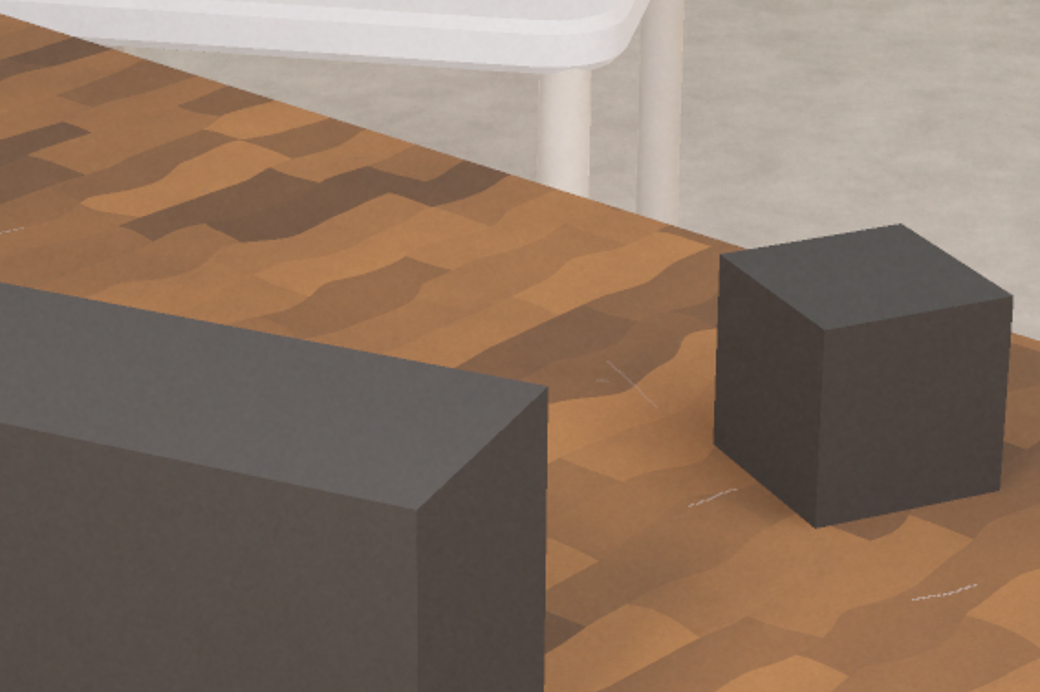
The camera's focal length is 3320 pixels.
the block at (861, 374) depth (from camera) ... 60.5 cm
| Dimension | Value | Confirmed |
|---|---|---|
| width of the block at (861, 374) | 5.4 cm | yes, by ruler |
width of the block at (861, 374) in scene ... 5.4 cm
